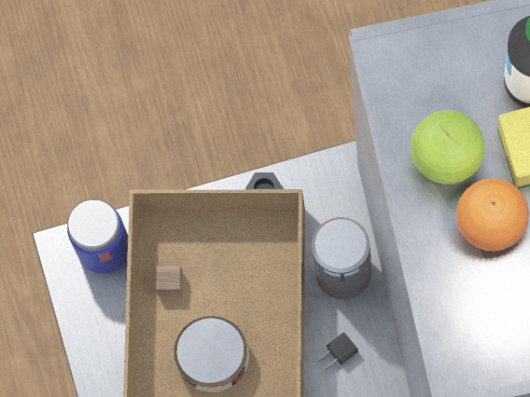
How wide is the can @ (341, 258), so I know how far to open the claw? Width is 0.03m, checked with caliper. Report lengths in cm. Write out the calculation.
Actual span ≈ 3.0 cm (as stated)
No estimate is needed, so the answer is 3.0 cm.
